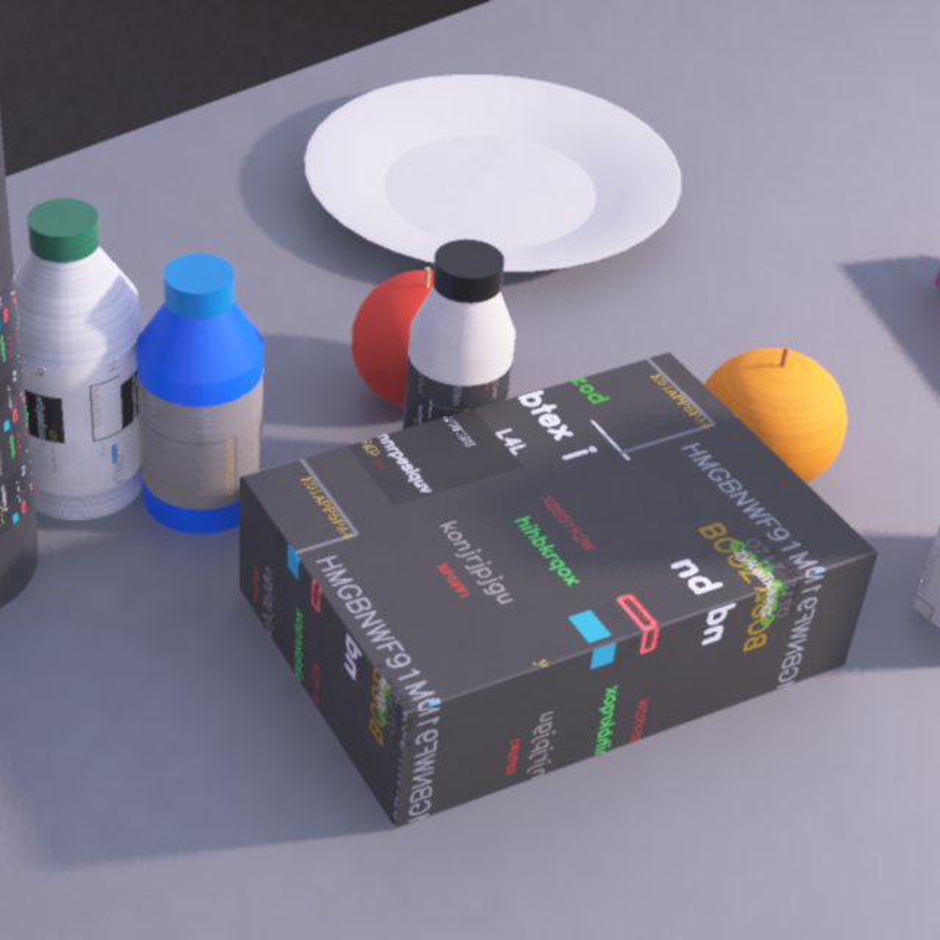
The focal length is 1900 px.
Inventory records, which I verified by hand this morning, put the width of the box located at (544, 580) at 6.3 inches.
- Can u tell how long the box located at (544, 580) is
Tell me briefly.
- 9 inches.
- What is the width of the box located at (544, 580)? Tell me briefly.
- 6.3 inches wide.
